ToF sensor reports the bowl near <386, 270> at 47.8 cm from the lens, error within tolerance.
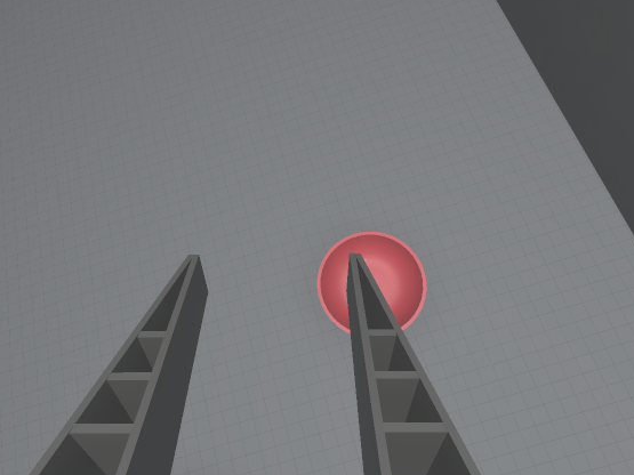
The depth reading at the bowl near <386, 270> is 47.8 cm.
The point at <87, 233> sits 53.2 cm from the camera.
